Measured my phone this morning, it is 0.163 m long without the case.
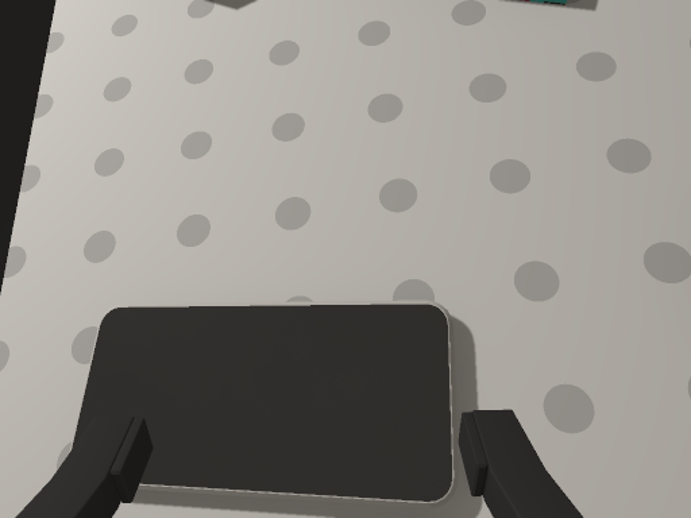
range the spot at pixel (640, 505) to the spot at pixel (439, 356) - 0.076 m
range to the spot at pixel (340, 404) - 0.18 m
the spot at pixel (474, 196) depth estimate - 0.21 m
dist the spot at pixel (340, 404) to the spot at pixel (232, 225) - 0.095 m
